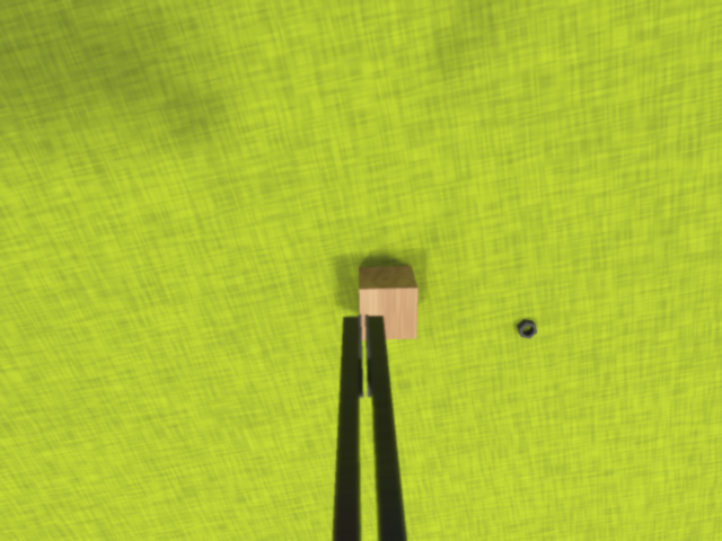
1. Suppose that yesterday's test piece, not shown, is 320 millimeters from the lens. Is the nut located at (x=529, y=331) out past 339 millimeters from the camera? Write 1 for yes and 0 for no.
0
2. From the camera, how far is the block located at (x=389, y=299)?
approximately 242 millimeters
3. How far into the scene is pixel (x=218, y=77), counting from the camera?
approximately 229 millimeters
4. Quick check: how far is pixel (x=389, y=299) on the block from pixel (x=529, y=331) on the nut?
approximately 96 millimeters
